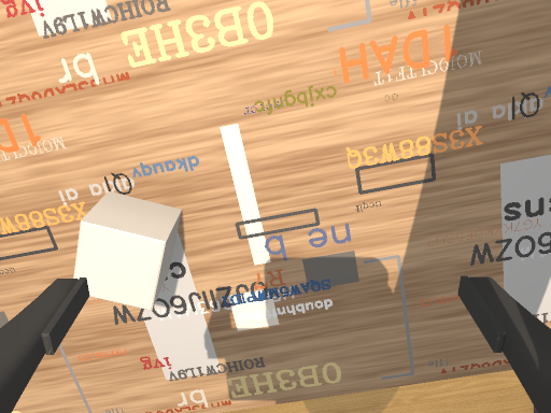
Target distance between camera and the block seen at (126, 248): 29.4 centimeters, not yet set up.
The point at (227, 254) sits 33 centimeters from the camera.
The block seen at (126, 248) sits 27.5 centimeters from the camera.
